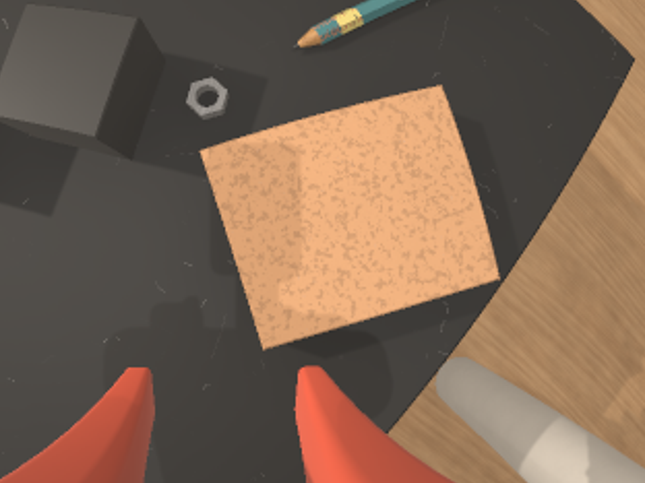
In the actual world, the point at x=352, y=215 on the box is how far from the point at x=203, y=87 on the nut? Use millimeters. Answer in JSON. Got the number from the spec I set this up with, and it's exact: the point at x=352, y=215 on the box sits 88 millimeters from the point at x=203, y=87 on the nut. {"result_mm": 88}
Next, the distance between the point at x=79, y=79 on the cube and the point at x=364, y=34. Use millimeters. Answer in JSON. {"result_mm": 130}
